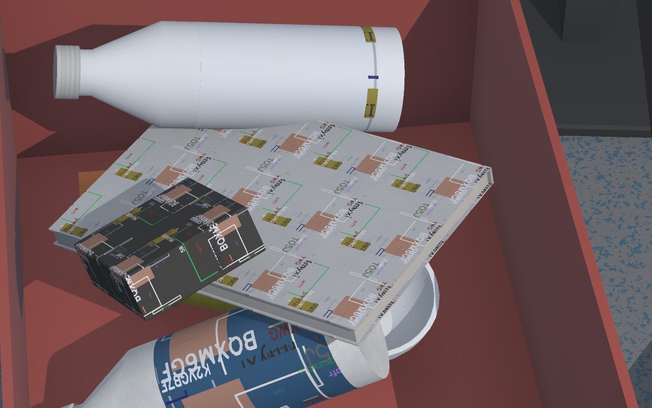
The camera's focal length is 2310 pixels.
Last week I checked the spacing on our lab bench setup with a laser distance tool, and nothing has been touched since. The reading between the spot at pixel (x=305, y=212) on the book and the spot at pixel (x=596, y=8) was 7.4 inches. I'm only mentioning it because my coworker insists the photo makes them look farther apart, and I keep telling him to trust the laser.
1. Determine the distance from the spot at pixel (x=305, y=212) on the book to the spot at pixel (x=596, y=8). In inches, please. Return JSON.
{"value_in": 7.4}
